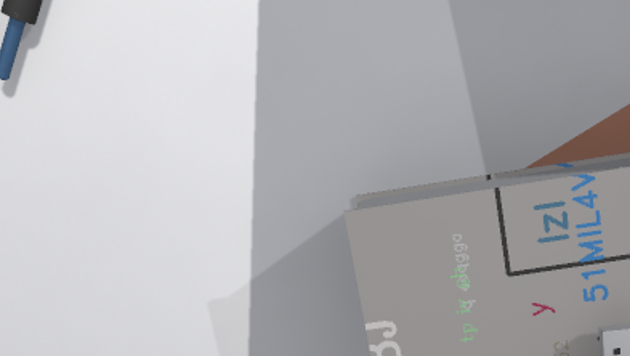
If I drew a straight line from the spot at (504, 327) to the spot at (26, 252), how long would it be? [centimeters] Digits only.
14.8
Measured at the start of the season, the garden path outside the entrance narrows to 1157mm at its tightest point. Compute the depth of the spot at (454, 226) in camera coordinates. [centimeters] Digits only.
17.4
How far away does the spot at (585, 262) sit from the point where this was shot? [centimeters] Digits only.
16.9
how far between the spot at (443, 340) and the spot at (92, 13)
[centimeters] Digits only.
13.6
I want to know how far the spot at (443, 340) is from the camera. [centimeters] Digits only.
17.8
